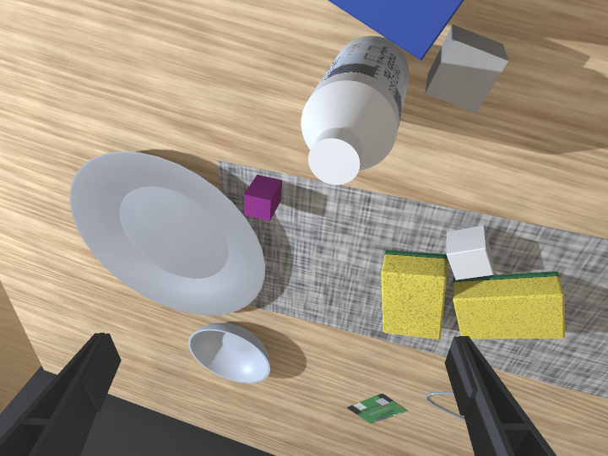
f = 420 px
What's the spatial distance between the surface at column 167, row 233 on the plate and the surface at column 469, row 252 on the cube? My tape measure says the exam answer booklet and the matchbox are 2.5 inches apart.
approx. 14 inches
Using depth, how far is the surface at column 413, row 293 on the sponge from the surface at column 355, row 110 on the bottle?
approx. 9.7 inches
